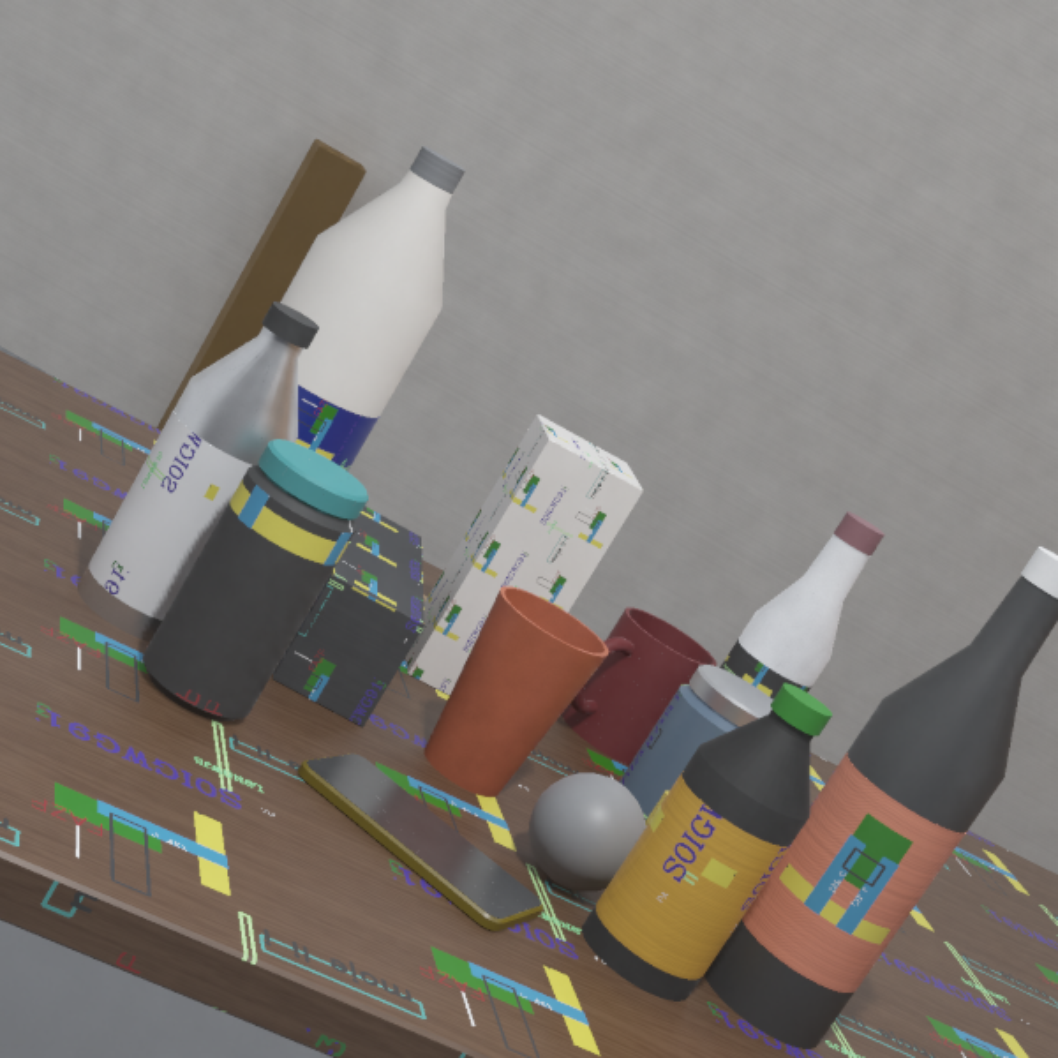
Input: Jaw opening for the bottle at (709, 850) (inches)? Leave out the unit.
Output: 2.7
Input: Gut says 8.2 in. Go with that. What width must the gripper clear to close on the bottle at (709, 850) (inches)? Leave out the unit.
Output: 2.7
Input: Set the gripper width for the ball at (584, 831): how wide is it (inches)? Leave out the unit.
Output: 2.3
